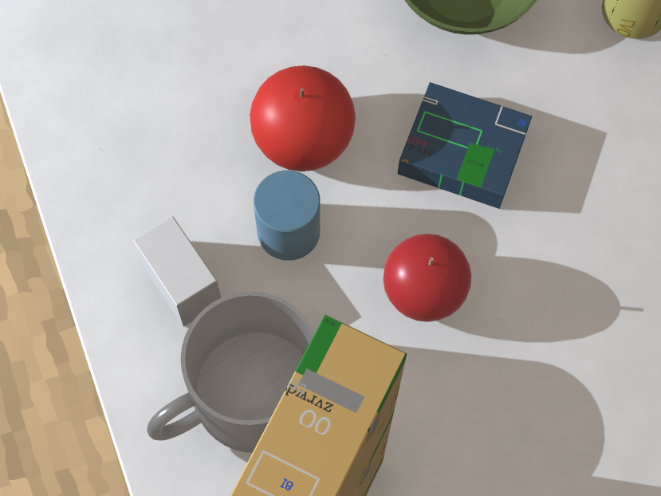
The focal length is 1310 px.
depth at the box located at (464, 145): 39 inches
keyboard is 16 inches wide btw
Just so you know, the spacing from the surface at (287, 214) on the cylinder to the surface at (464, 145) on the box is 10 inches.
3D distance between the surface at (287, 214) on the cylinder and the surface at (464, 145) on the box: 10 inches
